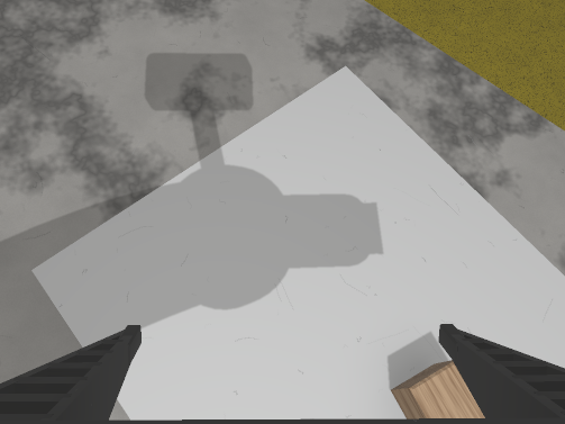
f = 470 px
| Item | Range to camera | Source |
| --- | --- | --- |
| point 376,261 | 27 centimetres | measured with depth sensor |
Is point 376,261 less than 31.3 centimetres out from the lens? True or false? true
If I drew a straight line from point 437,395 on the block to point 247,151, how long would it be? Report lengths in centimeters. 16.8 centimetres
